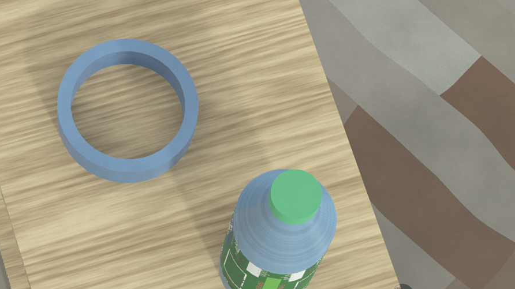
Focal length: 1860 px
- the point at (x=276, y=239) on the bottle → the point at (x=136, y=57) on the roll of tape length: 8.4 inches
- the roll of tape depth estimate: 49.3 inches
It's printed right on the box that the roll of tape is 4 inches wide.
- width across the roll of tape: 4 inches
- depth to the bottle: 47.2 inches
